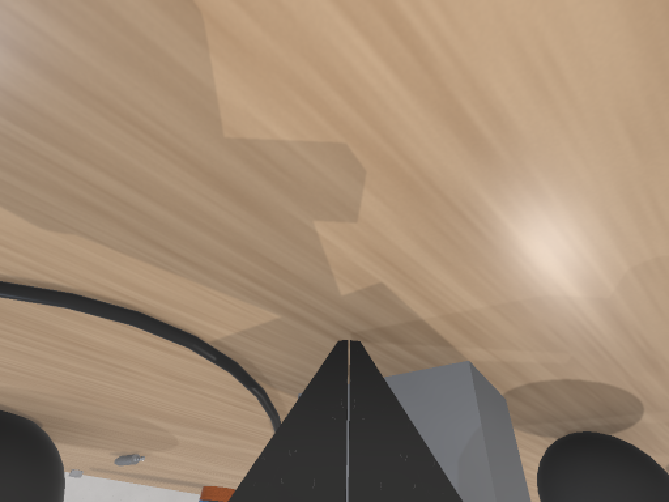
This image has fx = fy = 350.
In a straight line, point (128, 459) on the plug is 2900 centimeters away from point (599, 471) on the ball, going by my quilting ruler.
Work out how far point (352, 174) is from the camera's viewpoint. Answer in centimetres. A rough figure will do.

Maybe 7 centimeters.

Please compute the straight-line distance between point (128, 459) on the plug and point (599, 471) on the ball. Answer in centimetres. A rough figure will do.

It looks closer to 36 centimeters, so I'd double-check that 2900 centimeters.

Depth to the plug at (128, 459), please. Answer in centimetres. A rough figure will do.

The plug at (128, 459) sits about 32 centimeters away.

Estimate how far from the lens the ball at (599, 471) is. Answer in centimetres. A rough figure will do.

Somewhere near 15 centimeters.

